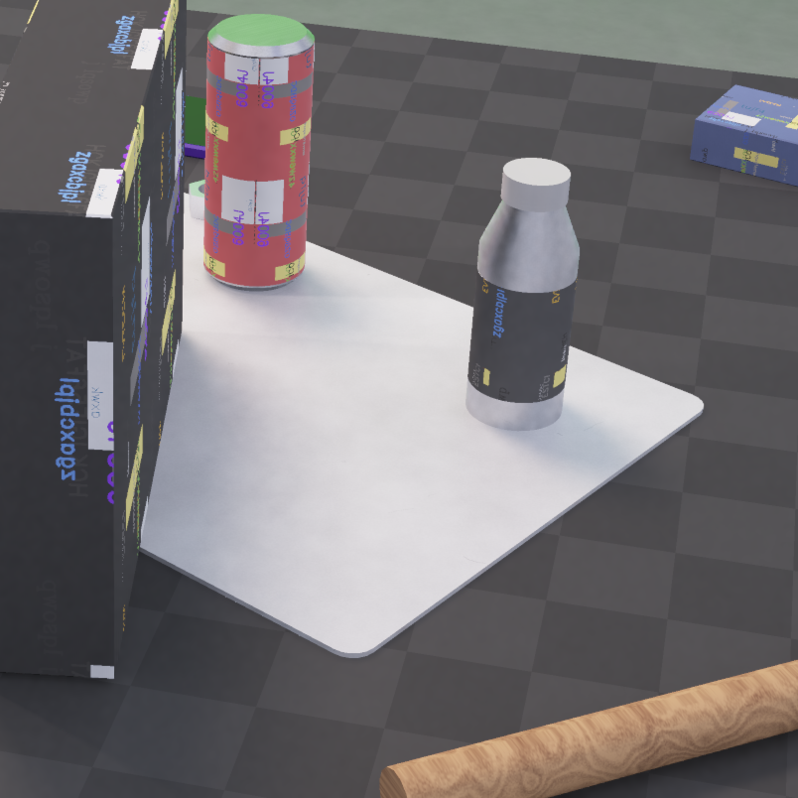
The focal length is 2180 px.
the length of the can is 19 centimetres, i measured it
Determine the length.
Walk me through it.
Physical size = 19.0 cm (your figure)
No estimate is needed, so the answer is 19.0 cm.
